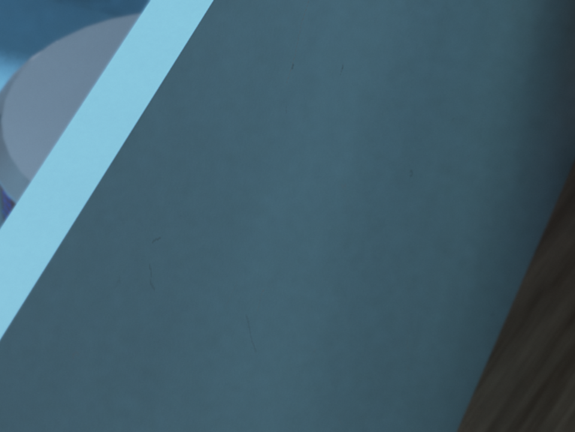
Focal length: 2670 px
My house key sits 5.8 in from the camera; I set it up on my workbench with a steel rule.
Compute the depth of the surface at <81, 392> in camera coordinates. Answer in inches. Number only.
13.5
